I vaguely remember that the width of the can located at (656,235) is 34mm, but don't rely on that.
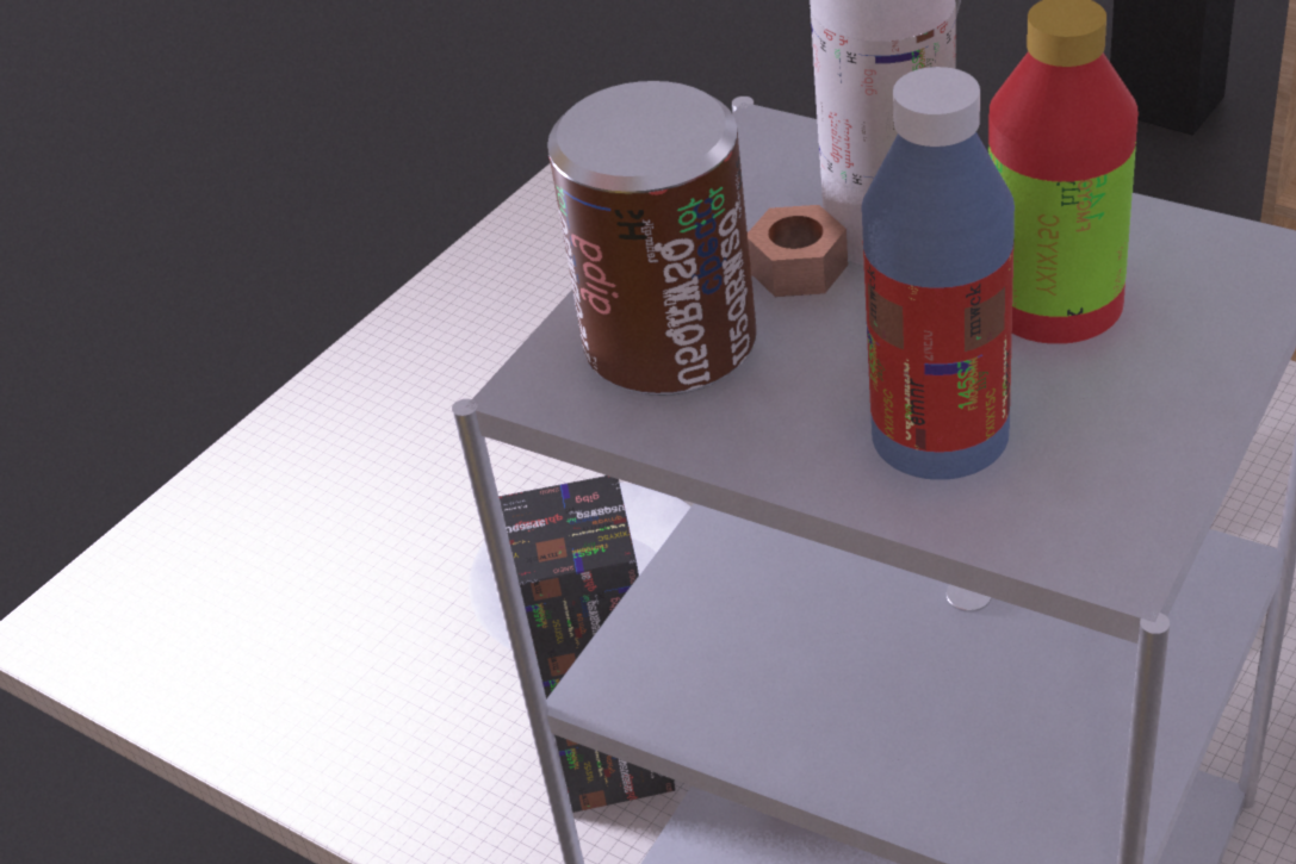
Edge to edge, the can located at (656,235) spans 72mm.
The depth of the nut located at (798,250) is 832mm.
